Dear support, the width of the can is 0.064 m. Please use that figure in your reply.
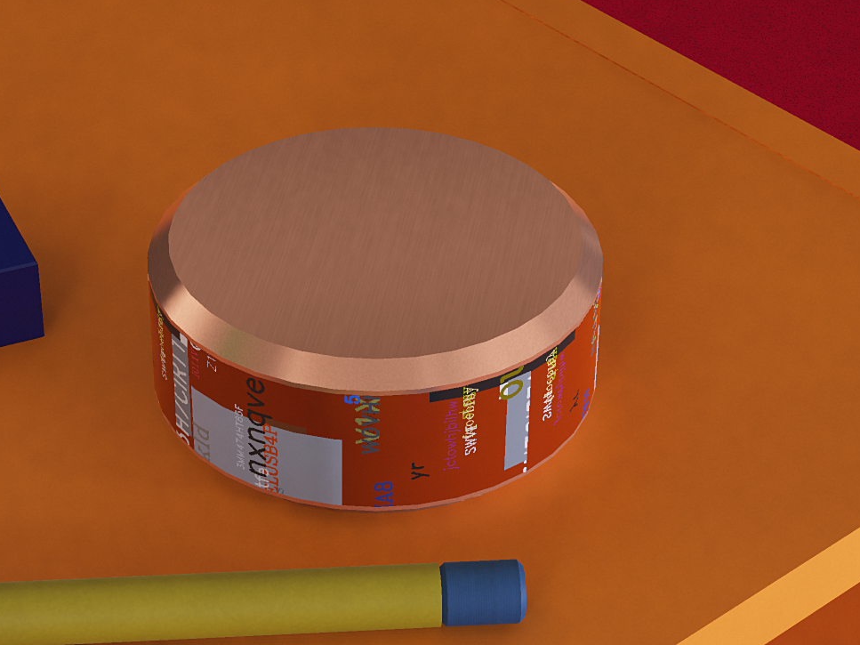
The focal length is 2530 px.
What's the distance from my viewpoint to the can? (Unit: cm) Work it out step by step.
True size ≈ 6.4 cm, as given
Edges: (150, 320), (598, 320)
Size in the image = 598 − 150 = 448 px
Distance = focal length × true size ÷ size in the image = 2530 × 6.4 ÷ 448 = 36.1 cm
